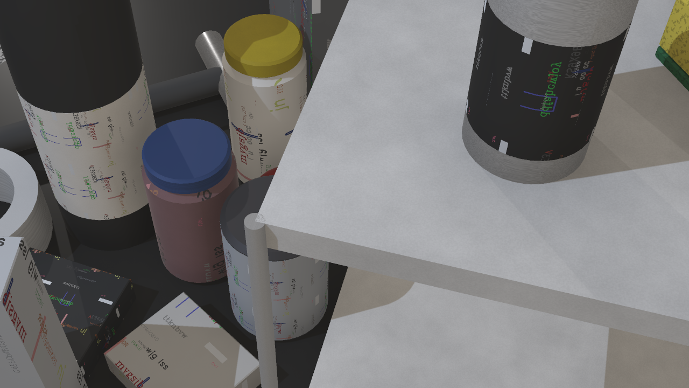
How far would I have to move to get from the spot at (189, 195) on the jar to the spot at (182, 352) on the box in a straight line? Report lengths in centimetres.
11.1
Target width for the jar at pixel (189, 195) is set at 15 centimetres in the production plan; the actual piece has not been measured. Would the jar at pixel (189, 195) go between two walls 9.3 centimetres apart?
yes
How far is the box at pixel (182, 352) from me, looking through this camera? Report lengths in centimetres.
61.9
